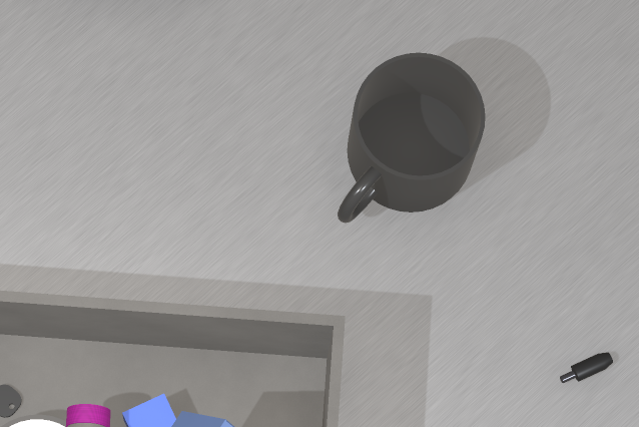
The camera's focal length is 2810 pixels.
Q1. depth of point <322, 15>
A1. 204 centimetres

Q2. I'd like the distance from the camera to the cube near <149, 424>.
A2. 193 centimetres

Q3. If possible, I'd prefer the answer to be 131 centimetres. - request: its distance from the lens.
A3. 193 centimetres

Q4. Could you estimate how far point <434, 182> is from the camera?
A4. 193 centimetres

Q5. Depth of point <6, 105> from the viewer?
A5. 201 centimetres

